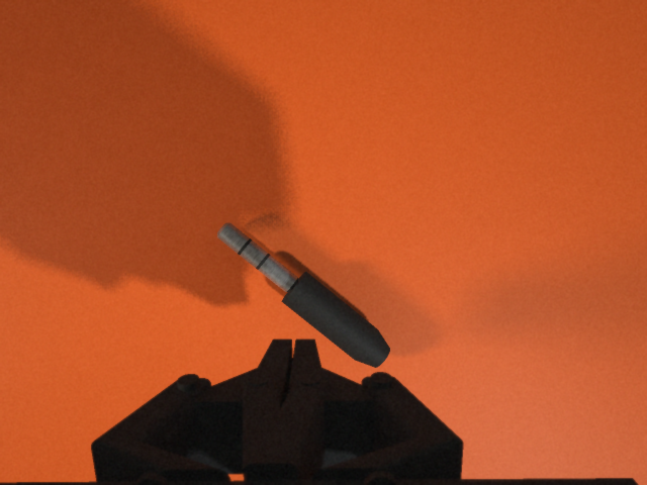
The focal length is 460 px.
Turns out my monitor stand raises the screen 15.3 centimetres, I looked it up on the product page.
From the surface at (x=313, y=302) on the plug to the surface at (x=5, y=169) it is 10.8 centimetres.
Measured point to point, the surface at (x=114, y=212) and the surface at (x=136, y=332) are 4.1 centimetres apart.
